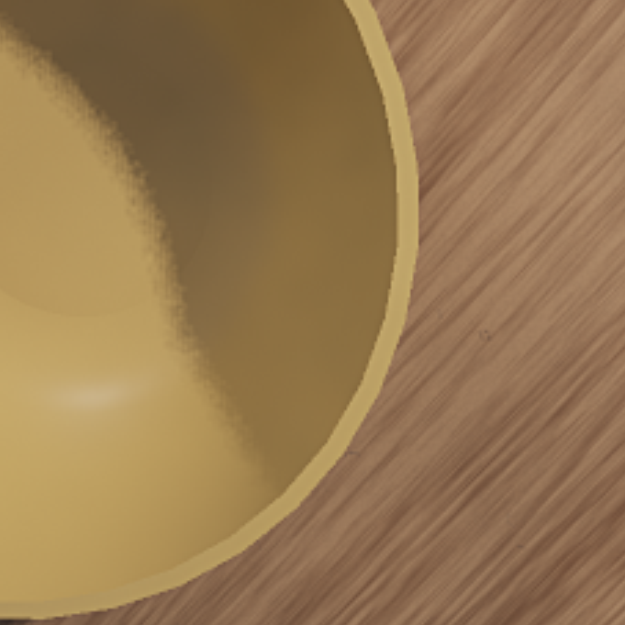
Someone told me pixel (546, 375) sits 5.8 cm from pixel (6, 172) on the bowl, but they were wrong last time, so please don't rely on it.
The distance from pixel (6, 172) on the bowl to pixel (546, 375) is 10.9 cm.
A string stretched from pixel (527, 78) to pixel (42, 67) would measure 8.8 cm.
